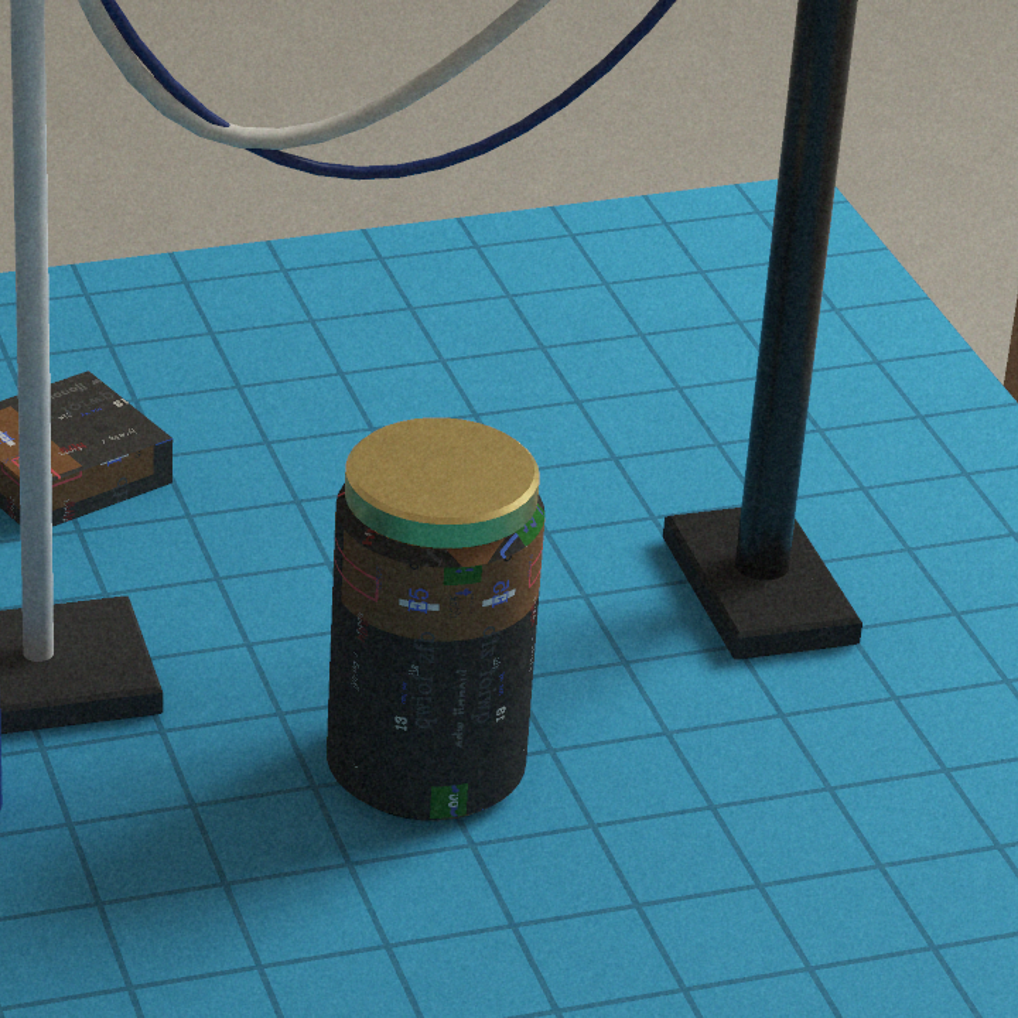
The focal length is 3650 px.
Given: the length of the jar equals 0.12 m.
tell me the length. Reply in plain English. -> The stated value is 0.12 m.
